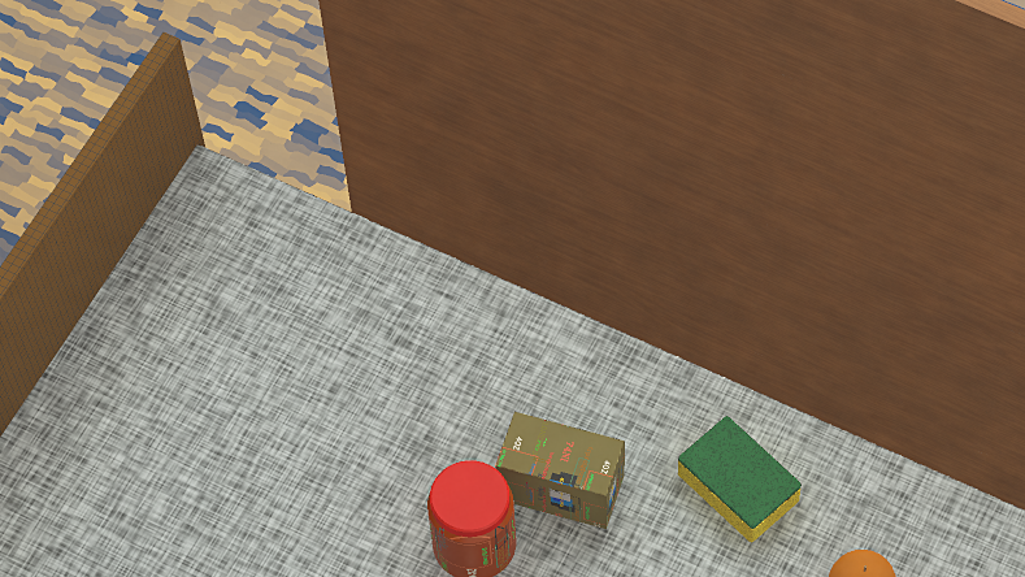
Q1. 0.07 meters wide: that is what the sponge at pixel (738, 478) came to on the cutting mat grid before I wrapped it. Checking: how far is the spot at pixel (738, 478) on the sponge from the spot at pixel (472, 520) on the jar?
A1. around 0.26 meters

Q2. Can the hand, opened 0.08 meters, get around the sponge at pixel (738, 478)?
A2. yep

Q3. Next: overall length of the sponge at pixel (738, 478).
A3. around 0.1 meters

